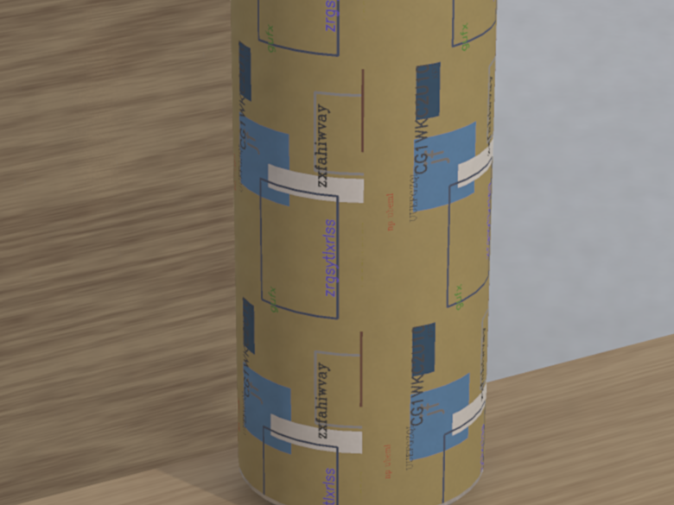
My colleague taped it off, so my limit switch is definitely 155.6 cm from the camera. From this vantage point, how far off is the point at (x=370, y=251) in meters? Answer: 0.495
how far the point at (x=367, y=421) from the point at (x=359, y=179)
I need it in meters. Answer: 0.053
